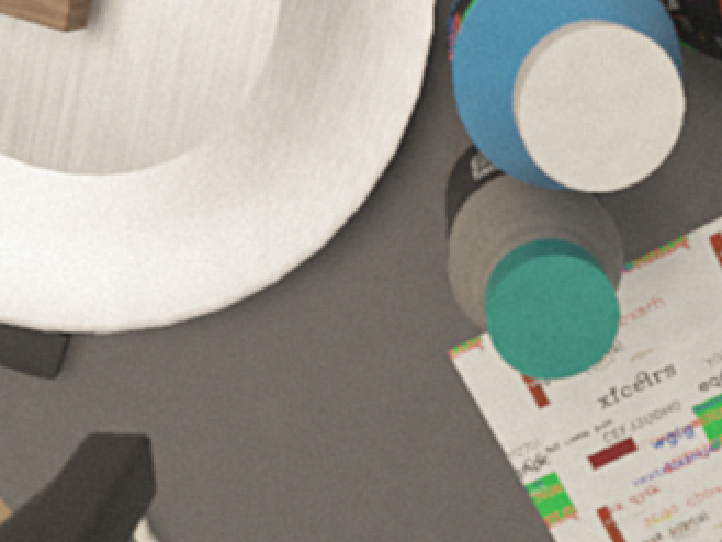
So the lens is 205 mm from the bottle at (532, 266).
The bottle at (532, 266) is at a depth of 205 mm.
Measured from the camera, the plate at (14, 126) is 326 mm away.
